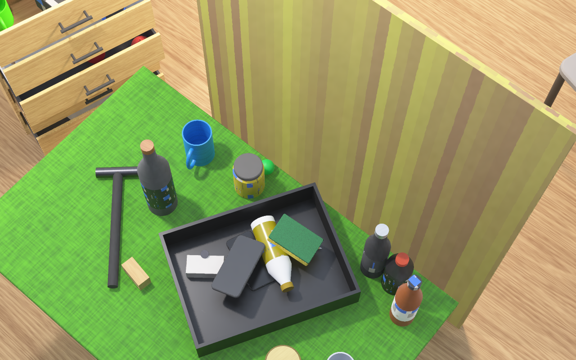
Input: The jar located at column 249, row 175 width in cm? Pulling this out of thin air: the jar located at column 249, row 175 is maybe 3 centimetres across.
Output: 8
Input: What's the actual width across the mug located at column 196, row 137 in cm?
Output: 7
